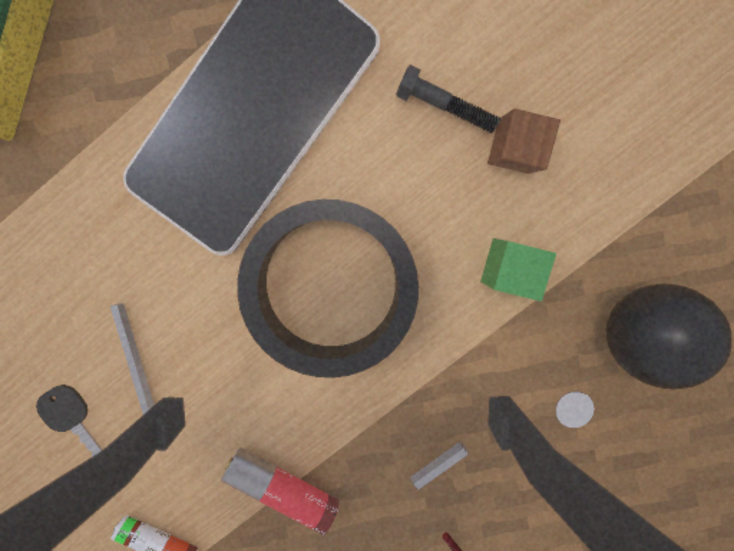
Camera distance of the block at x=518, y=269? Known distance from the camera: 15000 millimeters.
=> Roughly 234 millimeters. The 15000 millimeters figure must have the wrong number or unit.
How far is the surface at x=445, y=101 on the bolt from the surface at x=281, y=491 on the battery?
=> Around 239 millimeters
